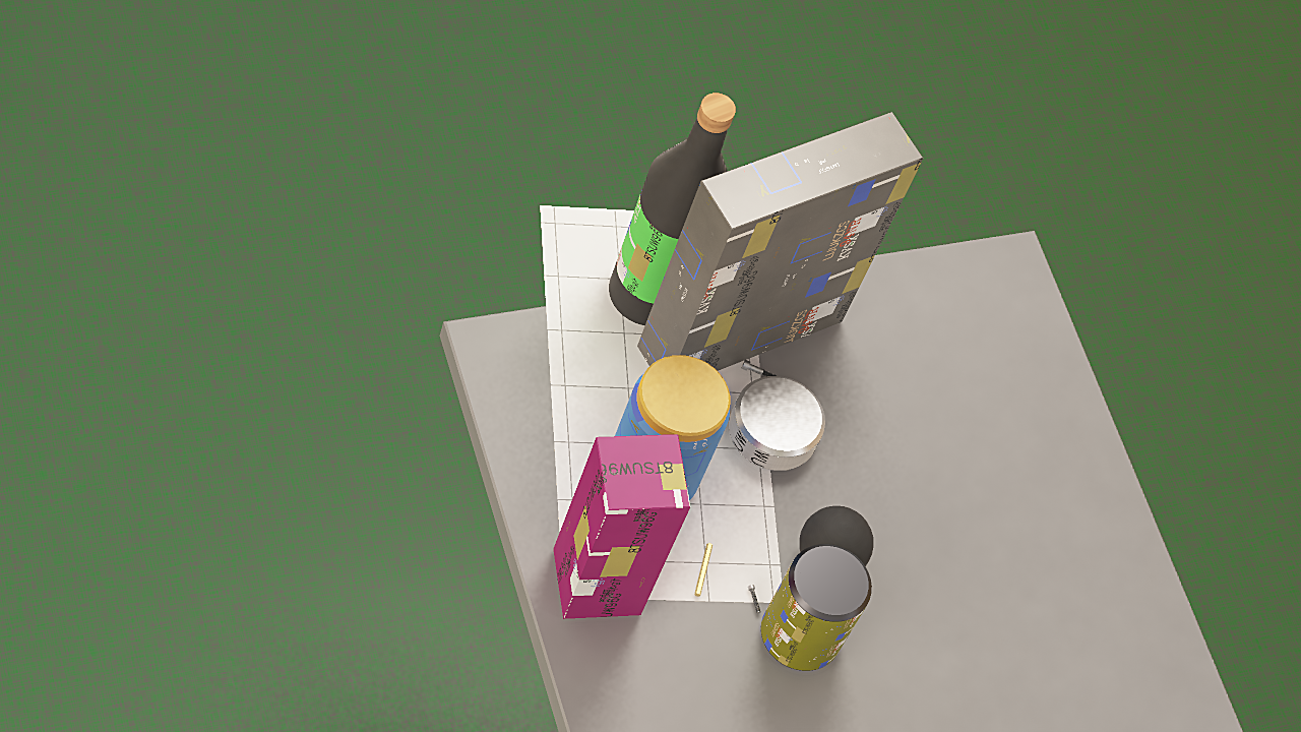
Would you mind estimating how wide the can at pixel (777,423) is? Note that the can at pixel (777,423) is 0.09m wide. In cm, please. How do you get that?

True span = 9.0 cm (as stated)
No estimate is needed, so the answer is 9.0 cm.
